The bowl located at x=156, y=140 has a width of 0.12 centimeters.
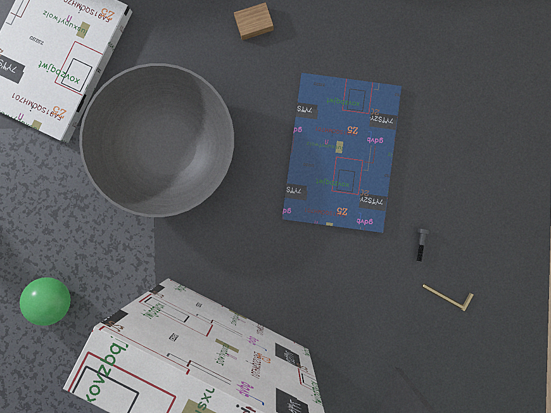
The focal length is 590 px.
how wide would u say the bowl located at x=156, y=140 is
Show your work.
0.12 centimeters can't be right, so I'll go by the picture.
Depth ≈ 68.5 cm
Opposite edges: (80, 140), (234, 140)
Span in the image = 234 - 80 = 154 px
True span = depth × span in the image / focal length = 68.5 × 154 / 590 = 17.9 cm
